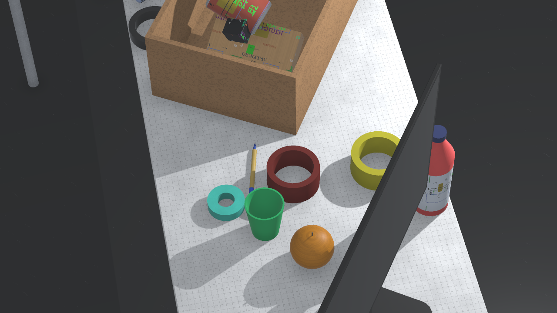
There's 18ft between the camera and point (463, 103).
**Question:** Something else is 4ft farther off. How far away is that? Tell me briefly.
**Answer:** It works out to 22ft.

